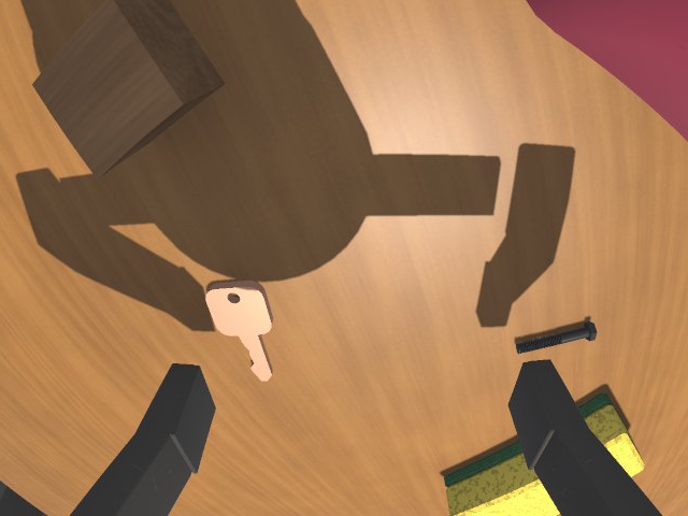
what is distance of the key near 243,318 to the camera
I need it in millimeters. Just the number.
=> 122
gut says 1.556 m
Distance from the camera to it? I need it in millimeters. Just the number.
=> 122
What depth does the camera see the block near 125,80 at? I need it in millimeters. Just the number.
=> 63
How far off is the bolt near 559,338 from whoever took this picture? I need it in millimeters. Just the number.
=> 124
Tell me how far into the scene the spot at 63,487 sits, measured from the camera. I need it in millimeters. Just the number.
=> 229
